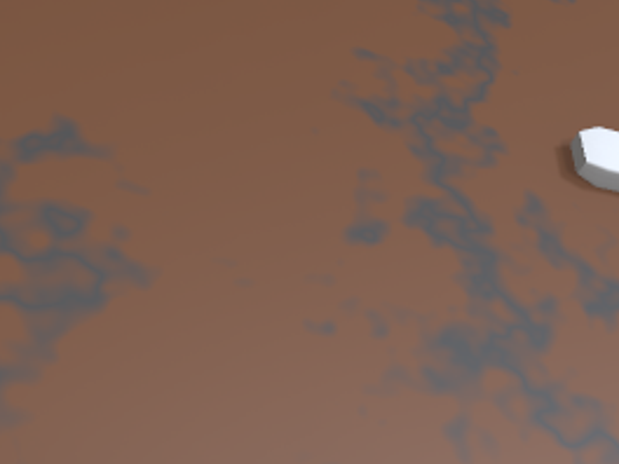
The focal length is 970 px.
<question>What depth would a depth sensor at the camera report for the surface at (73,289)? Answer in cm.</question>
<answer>19.9 centimetres.</answer>
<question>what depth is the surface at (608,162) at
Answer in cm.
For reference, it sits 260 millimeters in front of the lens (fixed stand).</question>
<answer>26 centimetres.</answer>
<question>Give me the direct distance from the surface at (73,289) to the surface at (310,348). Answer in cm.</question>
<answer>4.9 centimetres.</answer>
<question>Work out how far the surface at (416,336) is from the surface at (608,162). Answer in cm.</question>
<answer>8.5 centimetres.</answer>
